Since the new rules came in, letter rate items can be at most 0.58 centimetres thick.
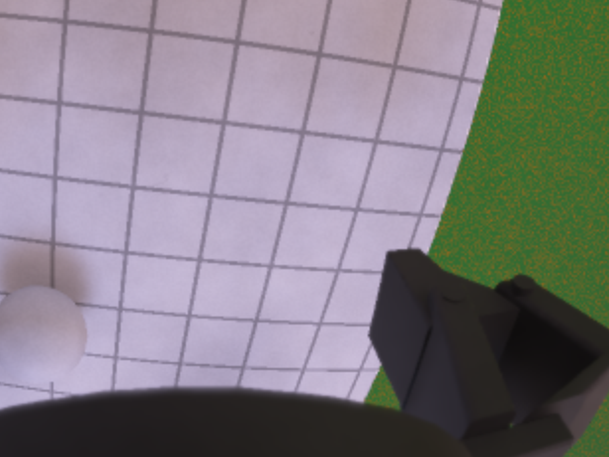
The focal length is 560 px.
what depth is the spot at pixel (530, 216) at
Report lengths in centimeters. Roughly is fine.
134
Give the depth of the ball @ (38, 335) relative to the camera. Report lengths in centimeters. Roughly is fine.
14
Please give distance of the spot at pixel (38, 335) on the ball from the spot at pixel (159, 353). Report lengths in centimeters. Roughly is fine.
5
